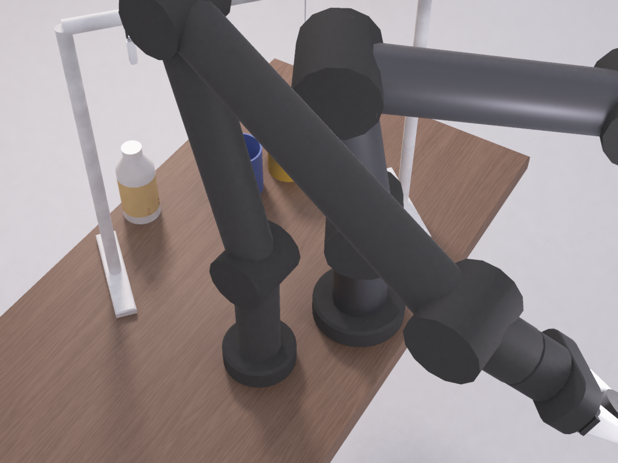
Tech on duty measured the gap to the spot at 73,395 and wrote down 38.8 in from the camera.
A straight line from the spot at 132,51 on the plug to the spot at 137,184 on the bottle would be 9.8 in long.
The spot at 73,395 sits 38.8 in from the camera.
